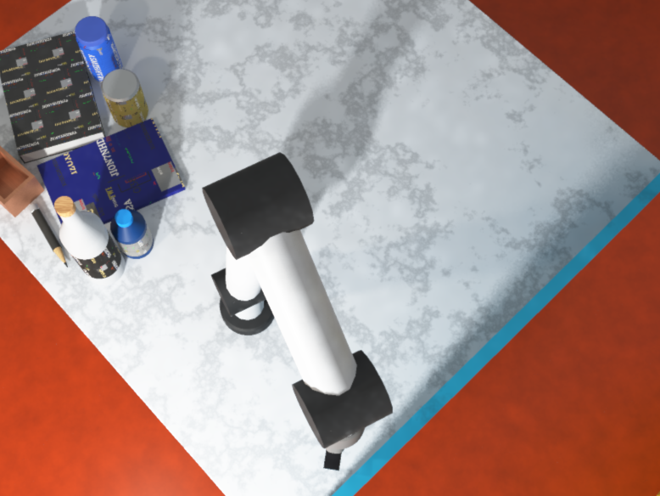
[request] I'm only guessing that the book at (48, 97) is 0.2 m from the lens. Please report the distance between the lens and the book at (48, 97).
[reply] 1.66 m
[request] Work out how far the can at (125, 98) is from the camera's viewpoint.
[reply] 1.58 m
